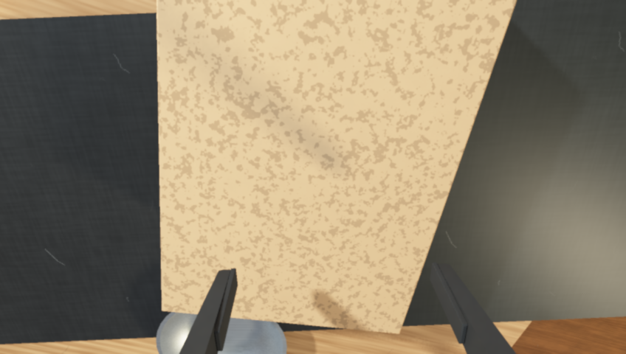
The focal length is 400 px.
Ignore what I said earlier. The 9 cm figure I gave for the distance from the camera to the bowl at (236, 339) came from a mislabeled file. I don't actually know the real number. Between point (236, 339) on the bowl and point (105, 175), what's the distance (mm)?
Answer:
Approximately 177 millimetres
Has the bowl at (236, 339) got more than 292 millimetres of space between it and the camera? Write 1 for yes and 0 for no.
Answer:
1
